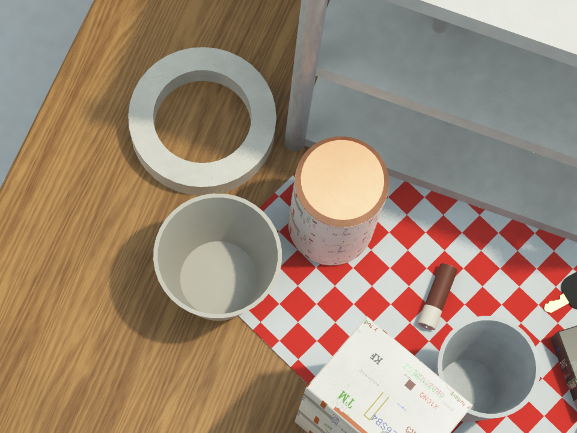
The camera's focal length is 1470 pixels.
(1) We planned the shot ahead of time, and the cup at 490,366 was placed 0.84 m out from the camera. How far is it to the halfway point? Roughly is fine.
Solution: 0.42 m
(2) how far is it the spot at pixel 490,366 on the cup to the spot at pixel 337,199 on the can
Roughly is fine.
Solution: 0.15 m
